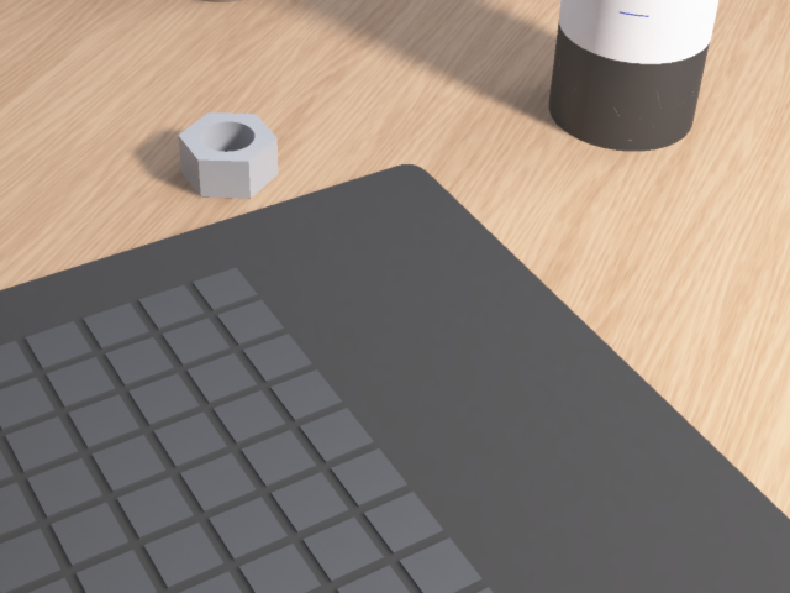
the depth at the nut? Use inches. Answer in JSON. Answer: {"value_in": 19.4}
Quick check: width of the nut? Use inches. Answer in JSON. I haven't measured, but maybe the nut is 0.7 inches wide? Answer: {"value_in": 1.4}
